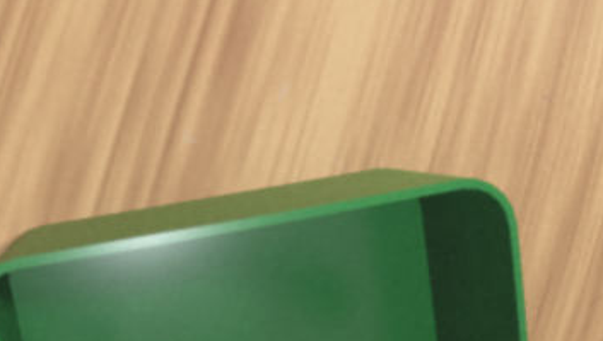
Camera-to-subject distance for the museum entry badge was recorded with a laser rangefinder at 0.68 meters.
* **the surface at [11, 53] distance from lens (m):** 0.18
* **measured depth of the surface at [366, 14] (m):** 0.2
